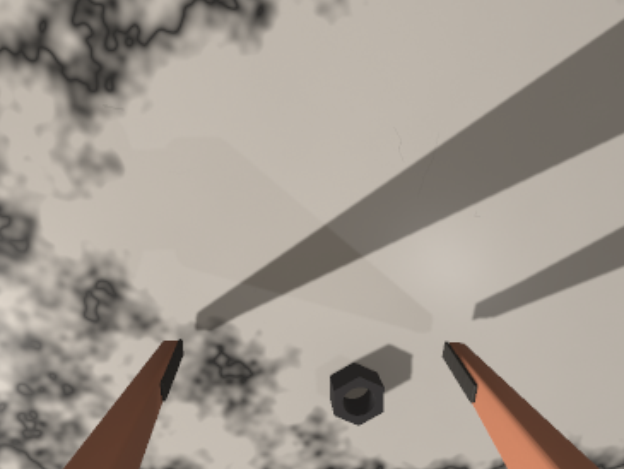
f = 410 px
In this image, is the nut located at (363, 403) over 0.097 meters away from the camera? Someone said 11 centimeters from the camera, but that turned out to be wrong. yes
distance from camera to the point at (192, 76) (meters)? ~0.108 meters
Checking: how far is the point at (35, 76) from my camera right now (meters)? ~0.103 meters
